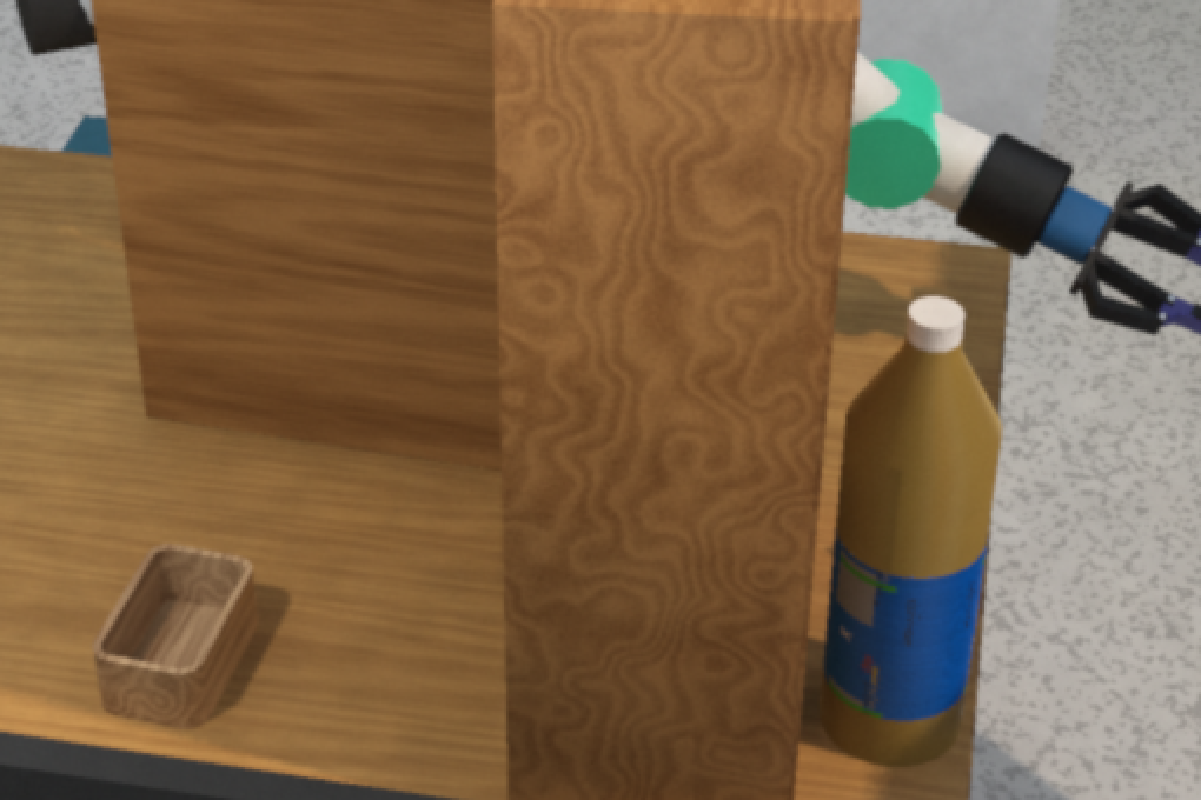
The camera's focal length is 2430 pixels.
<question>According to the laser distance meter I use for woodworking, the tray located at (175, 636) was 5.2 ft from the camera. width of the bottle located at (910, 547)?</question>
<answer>0.3 ft.</answer>
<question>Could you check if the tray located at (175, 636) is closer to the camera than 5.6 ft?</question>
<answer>Yes.</answer>
